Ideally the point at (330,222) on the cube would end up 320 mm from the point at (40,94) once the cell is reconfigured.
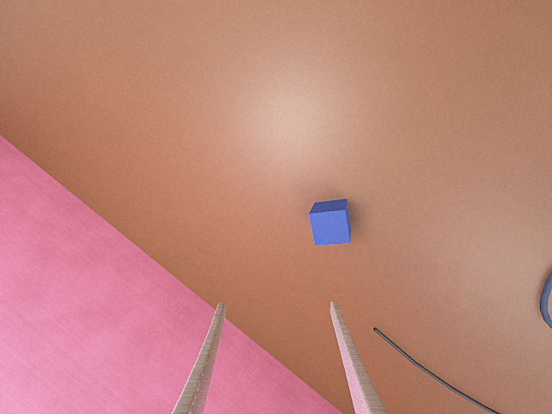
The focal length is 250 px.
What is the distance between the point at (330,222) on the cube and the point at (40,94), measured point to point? 393 mm
